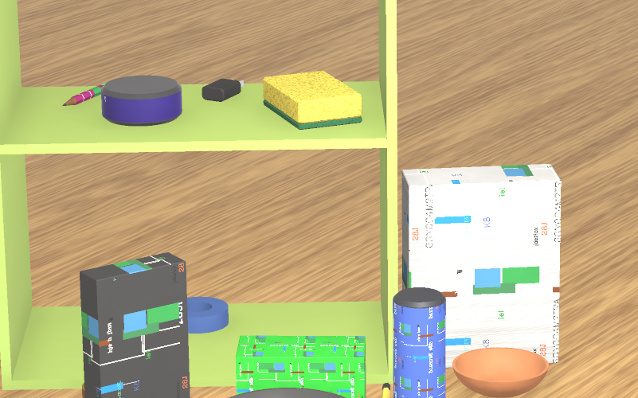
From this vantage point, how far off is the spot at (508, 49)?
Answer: 4.05 m
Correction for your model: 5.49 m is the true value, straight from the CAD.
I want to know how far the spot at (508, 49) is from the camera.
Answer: 5.49 m
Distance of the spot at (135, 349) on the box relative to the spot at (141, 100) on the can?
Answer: 0.39 m
